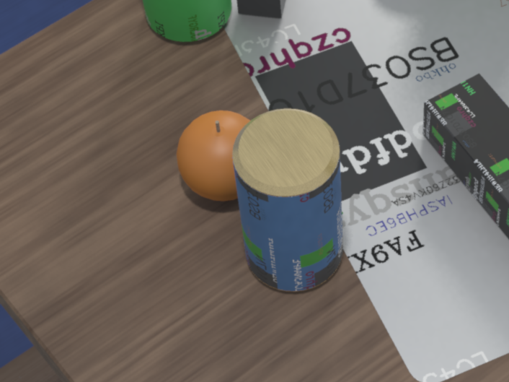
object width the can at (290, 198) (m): 0.064
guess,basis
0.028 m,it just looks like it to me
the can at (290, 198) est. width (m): 0.064
